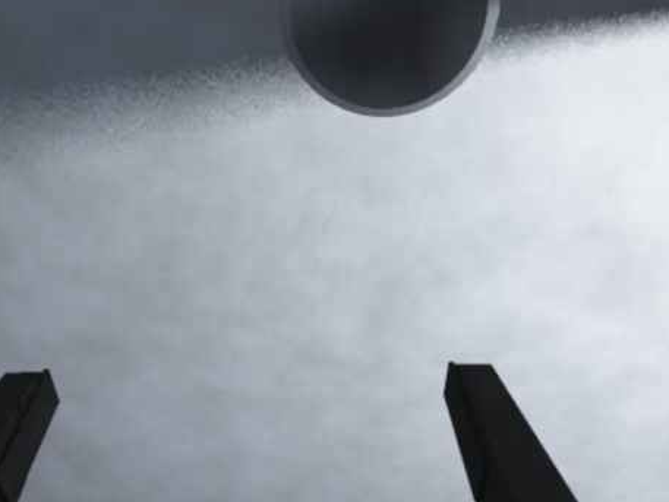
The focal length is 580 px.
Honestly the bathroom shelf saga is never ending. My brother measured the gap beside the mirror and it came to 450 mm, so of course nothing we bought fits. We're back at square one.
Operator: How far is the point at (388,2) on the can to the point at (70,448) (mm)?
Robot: 453
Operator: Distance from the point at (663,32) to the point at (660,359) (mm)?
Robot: 206
